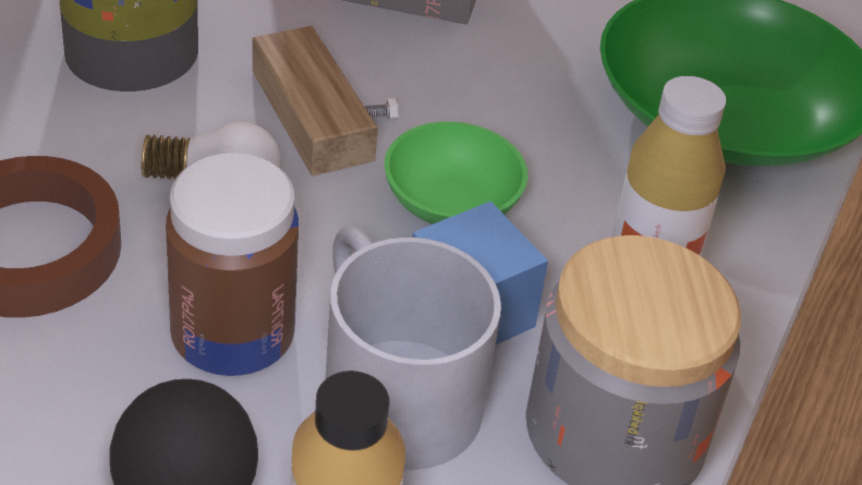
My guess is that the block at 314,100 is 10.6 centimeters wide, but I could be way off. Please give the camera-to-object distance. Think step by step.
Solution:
Physical size: about 4.8 cm
Opposite edges: (279, 118), (347, 80)
Size in the image = sqrt((347 - 279)^2 + (118 - 80)^2) = 78 px
Focal length: about 1390 px
Distance = focal length * physical size / size in the image = 1390 * 4.8 / 78 = 85.5 cm
